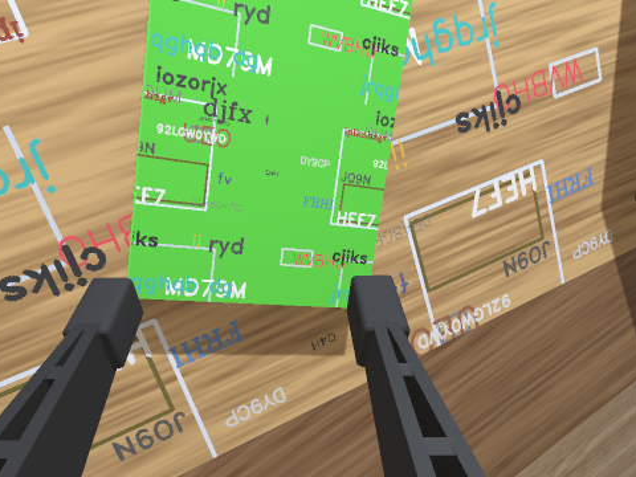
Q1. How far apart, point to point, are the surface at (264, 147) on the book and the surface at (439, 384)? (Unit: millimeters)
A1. 188

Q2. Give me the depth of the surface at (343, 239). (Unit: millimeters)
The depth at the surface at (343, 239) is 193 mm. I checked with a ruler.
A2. 193

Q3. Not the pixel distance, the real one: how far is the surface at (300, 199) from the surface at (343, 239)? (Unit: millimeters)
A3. 31

